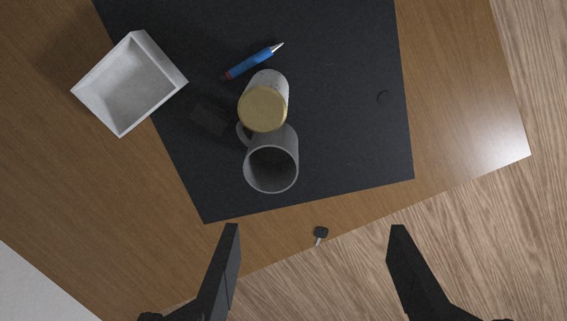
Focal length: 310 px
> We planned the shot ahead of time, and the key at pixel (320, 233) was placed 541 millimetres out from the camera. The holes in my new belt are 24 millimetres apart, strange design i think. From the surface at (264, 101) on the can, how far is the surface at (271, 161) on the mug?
about 158 millimetres
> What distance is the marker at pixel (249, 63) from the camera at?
about 405 millimetres
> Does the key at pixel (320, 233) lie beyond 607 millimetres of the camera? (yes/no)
no
